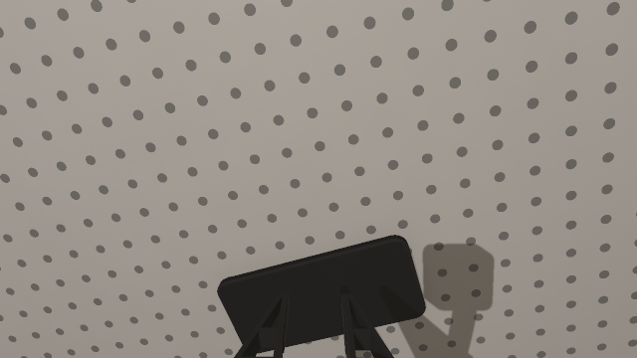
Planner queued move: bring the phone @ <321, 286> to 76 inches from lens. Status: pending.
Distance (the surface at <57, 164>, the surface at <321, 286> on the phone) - 8 inches
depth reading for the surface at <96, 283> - 12 inches
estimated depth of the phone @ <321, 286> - 11 inches
